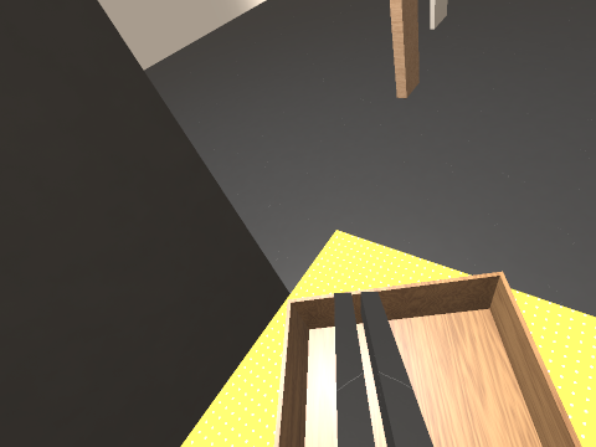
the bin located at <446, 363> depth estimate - 23 cm
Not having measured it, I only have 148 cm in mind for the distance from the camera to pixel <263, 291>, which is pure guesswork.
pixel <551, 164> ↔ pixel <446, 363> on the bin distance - 150 cm
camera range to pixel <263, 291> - 67 cm
